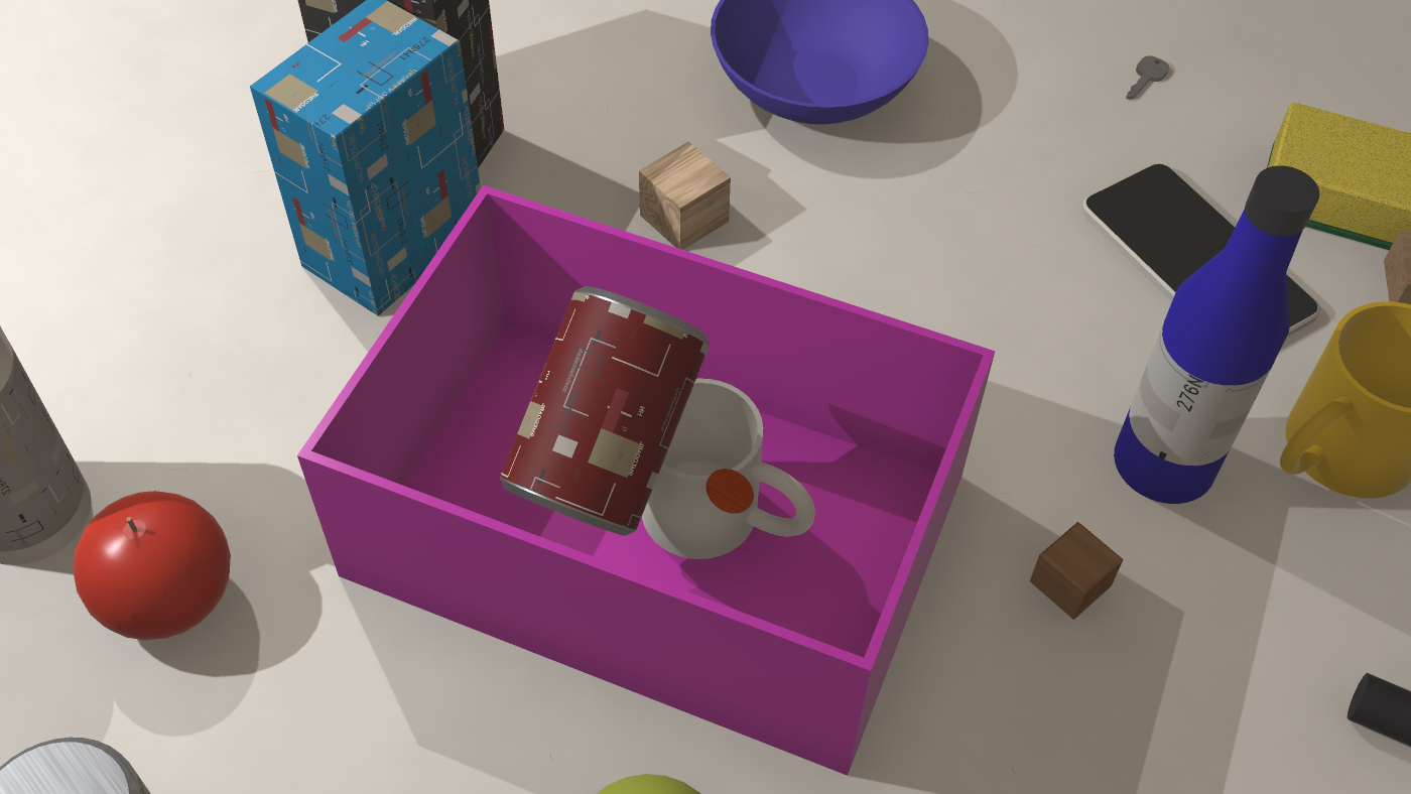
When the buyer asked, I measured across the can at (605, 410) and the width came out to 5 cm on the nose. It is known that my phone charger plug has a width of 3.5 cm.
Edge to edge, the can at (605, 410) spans 5 cm.
